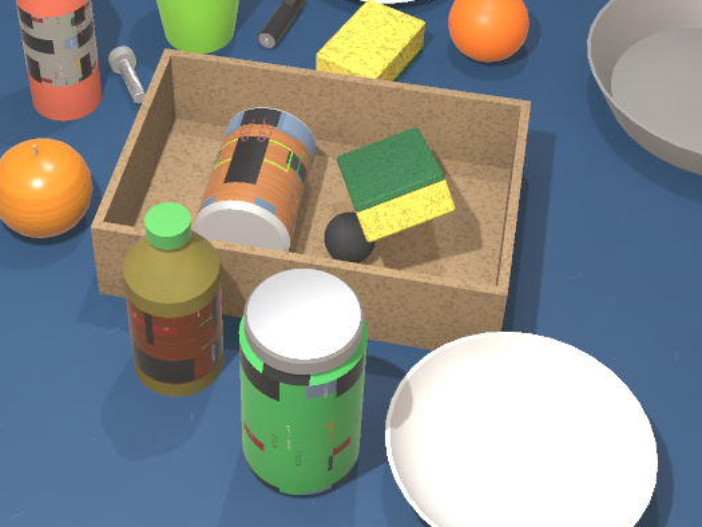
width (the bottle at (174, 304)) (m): 0.062
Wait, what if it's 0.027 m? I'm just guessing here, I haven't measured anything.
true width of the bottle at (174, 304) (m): 0.062
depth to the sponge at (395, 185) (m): 1.014
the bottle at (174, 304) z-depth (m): 0.922
